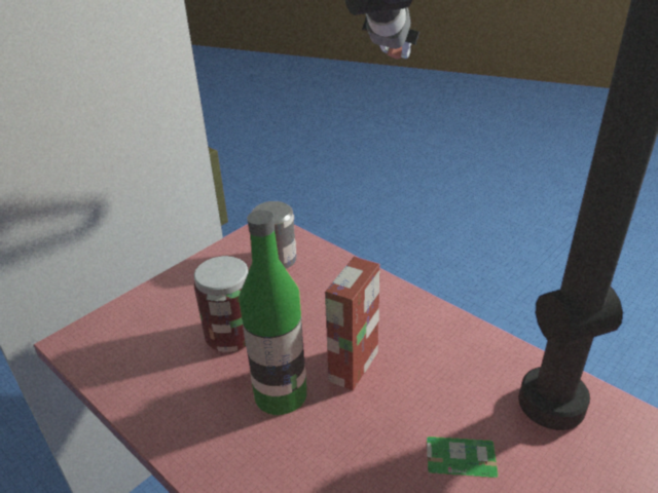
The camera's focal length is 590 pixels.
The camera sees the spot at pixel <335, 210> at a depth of 266.3 cm.
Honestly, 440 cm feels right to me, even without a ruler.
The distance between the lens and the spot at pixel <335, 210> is 266.3 cm.
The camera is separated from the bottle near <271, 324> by 72 cm.
